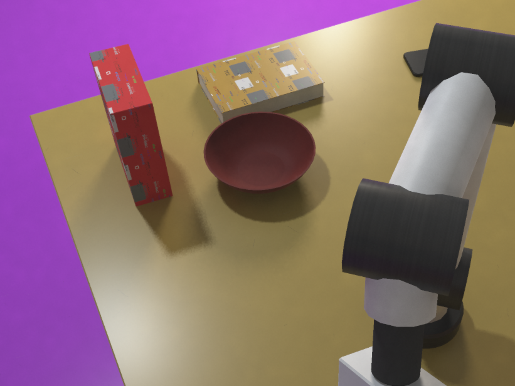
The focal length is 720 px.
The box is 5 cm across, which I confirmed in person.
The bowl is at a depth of 95 cm.
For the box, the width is 5 cm.
